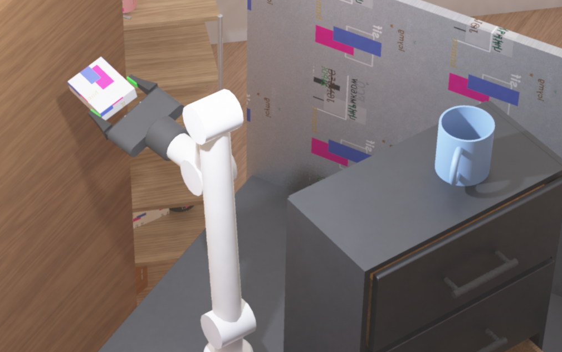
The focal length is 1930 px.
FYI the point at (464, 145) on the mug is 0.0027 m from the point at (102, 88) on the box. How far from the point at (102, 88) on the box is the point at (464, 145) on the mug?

0.0027 m can't be right. It looks like about 0.69 m.

